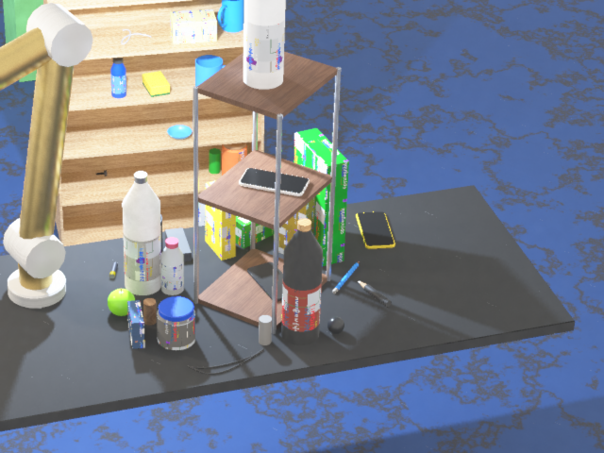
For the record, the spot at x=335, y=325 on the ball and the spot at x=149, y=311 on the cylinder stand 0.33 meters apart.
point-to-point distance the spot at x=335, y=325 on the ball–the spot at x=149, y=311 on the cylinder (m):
0.33
